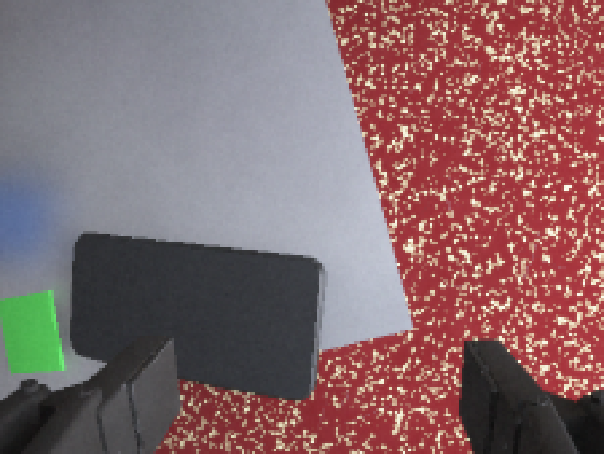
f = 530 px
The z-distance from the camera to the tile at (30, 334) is 30 cm.
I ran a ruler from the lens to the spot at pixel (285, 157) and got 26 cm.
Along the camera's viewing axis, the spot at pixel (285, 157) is 26 cm out.
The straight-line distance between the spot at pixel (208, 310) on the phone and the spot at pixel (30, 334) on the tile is 13 cm.
